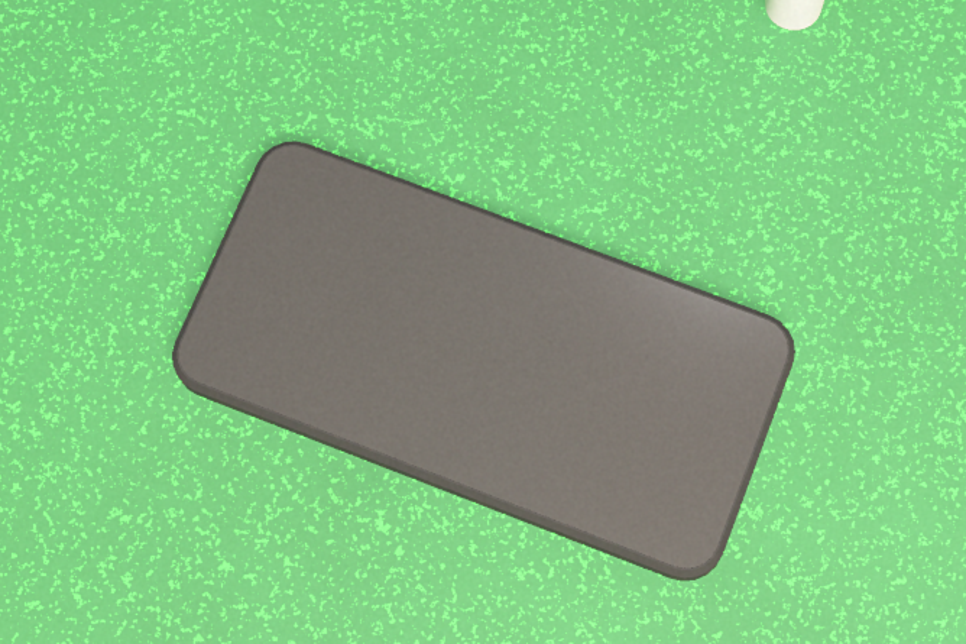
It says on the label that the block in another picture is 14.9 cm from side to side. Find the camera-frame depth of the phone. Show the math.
Real span ~ 6.9 cm
Edge pixels: (434, 486), (531, 227)
Apparent span = sqrt((531 - 434)**2 + (486 - 227)**2) = 277 px
Focal length ~ 2060 px
Distance = focal length * real span / apparent span = 2060 * 6.9 / 277 = 51.3 cm
